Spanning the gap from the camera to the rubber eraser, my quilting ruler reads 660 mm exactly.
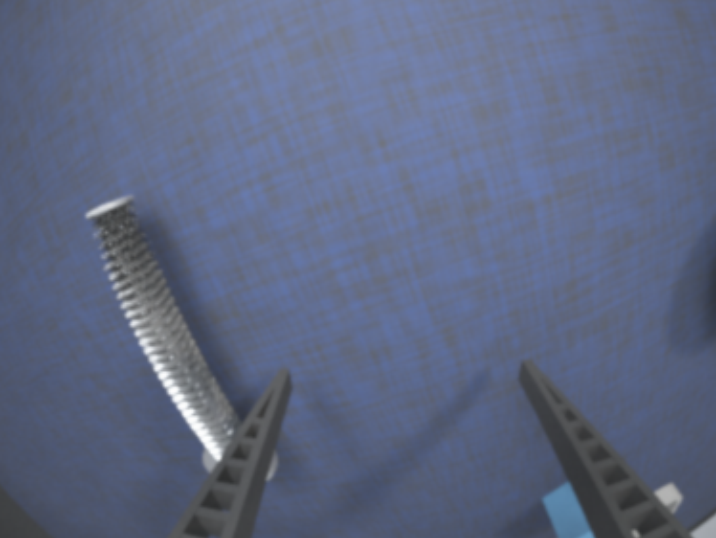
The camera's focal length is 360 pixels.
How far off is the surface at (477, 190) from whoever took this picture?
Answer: 111 mm.
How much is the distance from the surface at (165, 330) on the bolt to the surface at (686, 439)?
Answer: 337 mm.
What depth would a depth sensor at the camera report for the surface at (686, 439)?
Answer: 165 mm.
